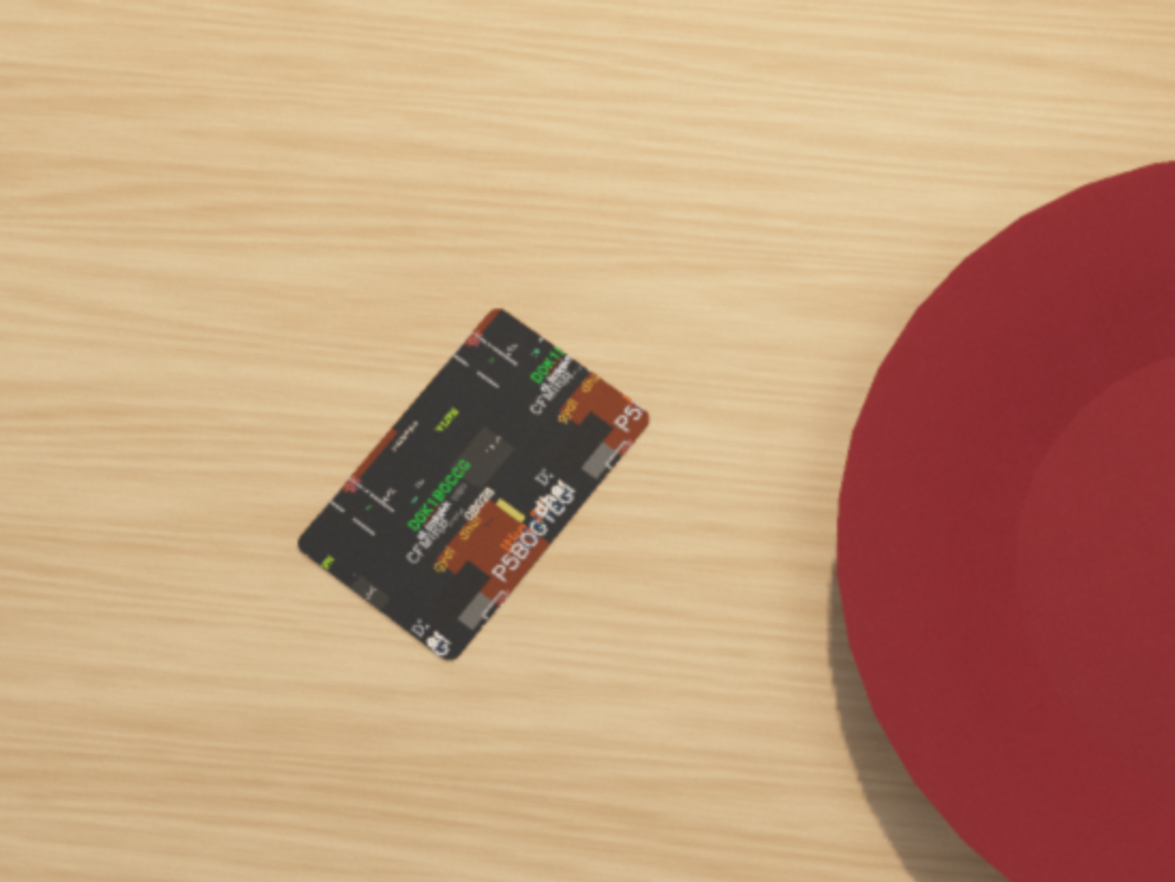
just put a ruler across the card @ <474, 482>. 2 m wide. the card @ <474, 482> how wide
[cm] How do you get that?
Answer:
2 m can't be right, so I'll go by the picture.
Distance ≈ 75.7 cm
Edge pixels: (398, 419), (548, 542)
Span in pixels = √((548 - 398)² + (542 - 419)²) = 194 px
Focal length ≈ 2870 px
Physical span = distance × span in pixels / focal length = 75.7 × 194 / 2870 = 5.1 cm
